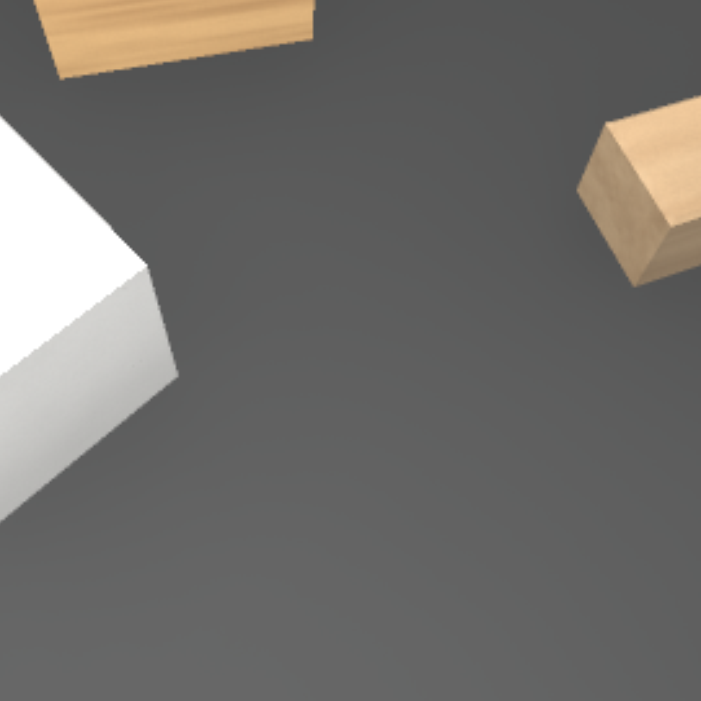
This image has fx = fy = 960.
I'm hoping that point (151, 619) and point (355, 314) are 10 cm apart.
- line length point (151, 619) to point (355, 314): 7 cm
